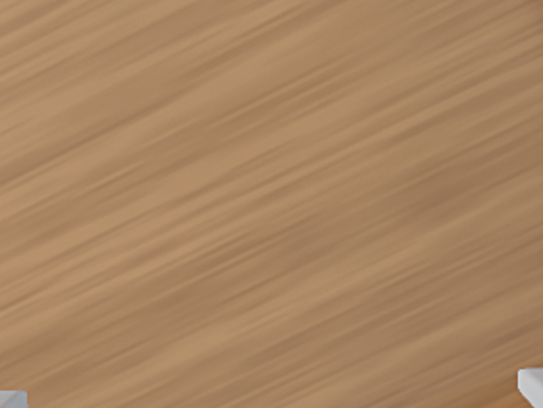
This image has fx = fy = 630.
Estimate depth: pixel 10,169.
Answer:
0.182 metres
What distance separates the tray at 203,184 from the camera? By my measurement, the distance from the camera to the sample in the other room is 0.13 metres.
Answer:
0.184 metres
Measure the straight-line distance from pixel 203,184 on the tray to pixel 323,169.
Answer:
0.035 metres
